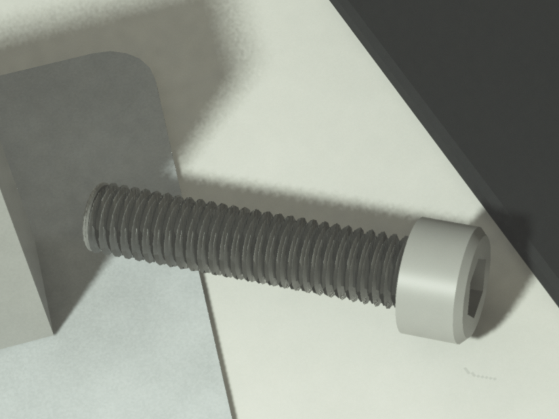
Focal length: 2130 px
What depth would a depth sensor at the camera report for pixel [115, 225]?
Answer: 572 mm.
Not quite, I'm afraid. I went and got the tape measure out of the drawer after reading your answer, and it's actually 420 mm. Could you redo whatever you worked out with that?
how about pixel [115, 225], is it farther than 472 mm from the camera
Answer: No.
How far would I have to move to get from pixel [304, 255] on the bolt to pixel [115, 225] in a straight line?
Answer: 39 mm.
